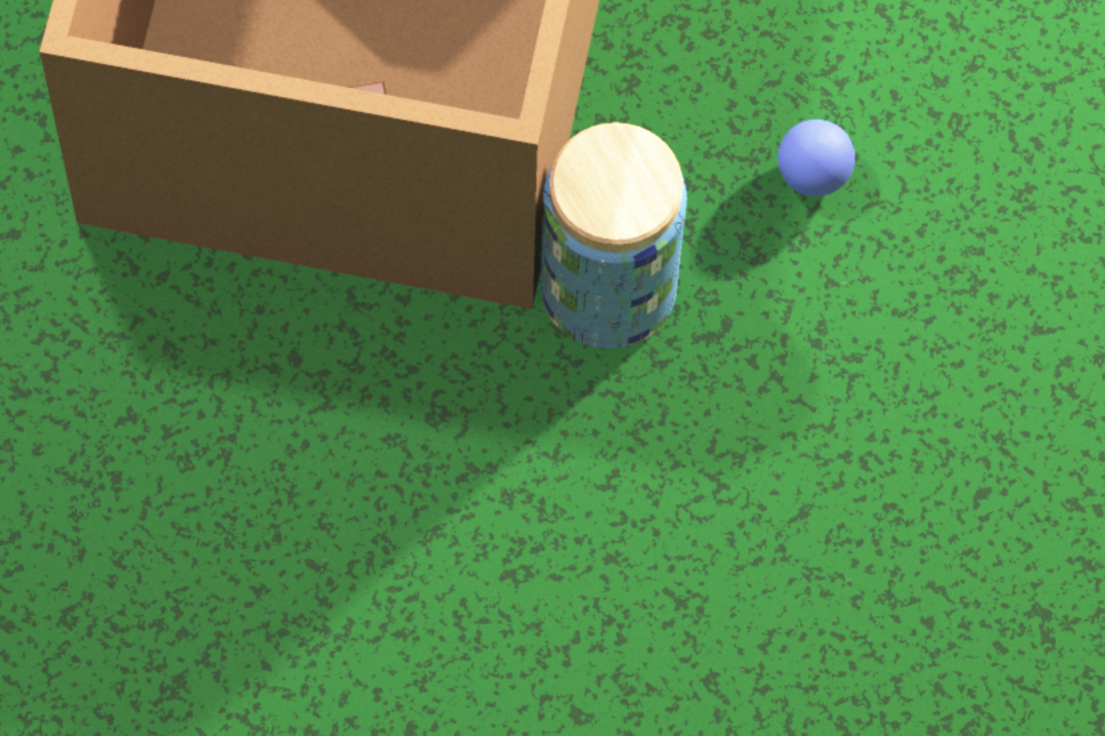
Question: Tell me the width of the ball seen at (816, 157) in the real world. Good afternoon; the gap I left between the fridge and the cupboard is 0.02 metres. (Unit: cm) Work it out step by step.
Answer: Distance ~ 235.9 cm
Endpoints: (789, 184), (843, 131)
Size in pixels = sqrt((843 - 789)**2 + (184 - 131)**2) = 76 px
Focal length ~ 4260 px
Physical size = distance * size in pixels / focal length = 235.9 * 76 / 4260 = 4.2 cm
